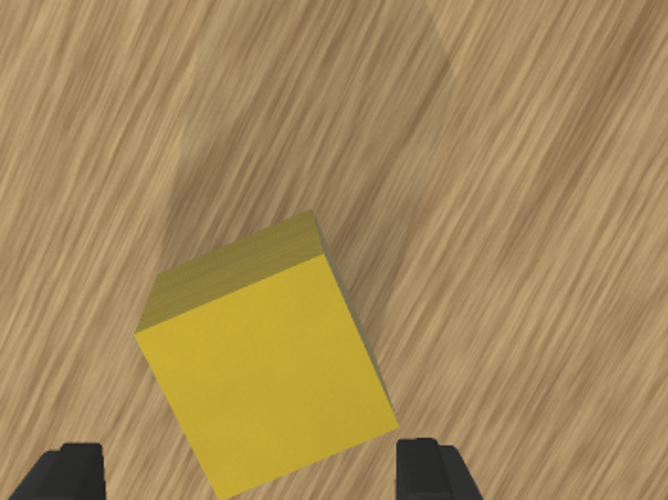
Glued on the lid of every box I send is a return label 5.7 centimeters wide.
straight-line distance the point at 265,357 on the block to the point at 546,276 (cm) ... 10.6
